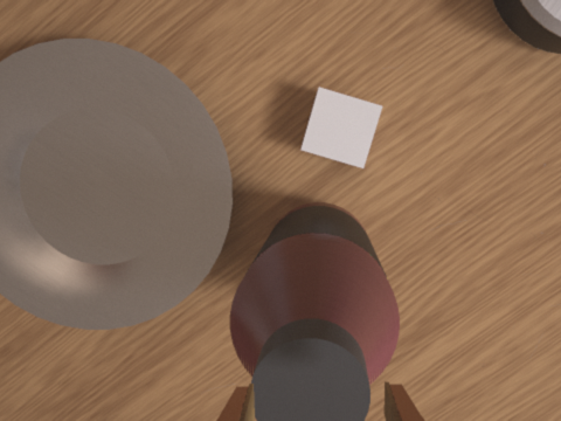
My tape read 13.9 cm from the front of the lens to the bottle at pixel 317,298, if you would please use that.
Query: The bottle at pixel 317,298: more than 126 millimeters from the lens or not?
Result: Yes
